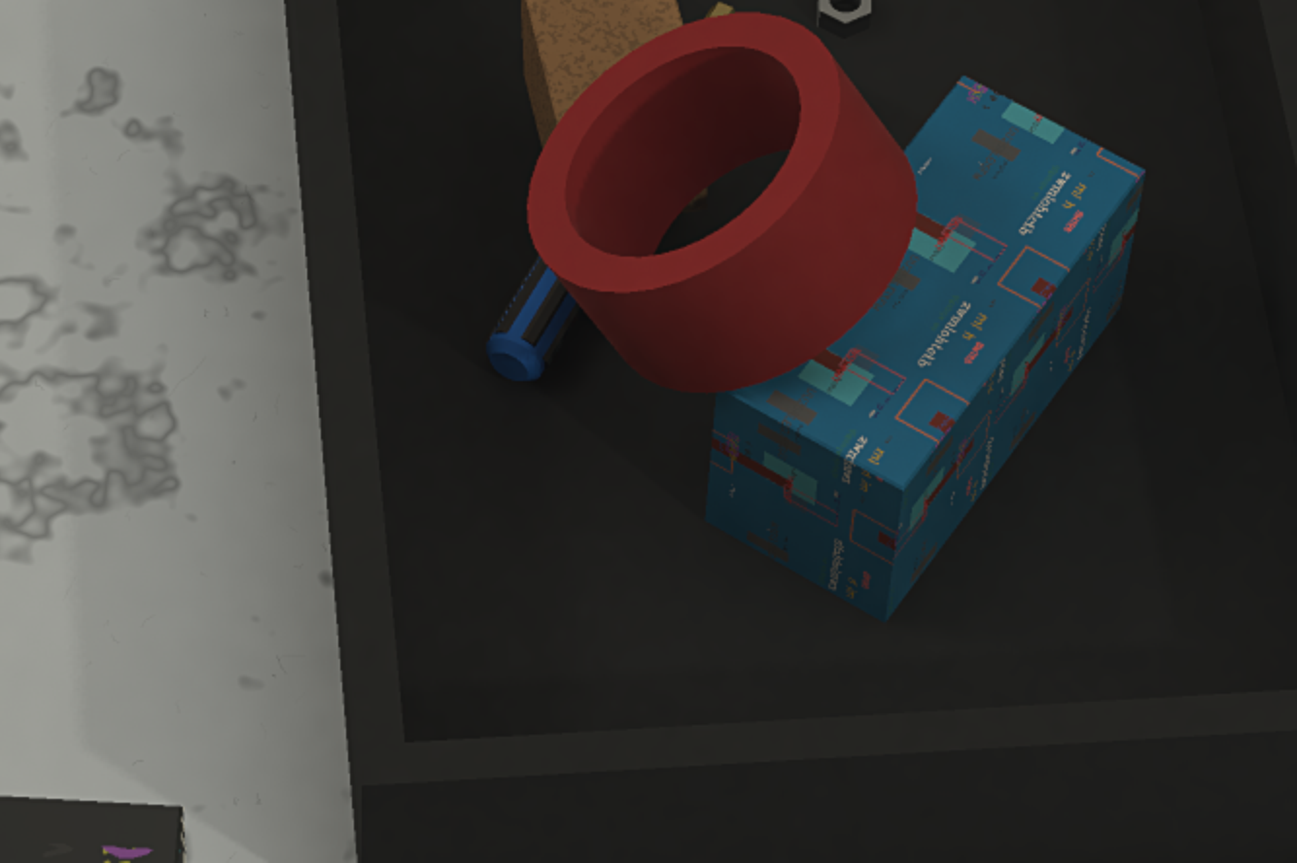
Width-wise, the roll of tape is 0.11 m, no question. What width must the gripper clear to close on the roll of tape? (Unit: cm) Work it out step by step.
True size ≈ 11.0 cm (from the question)
No estimate is needed, so the answer is 11.0 cm.
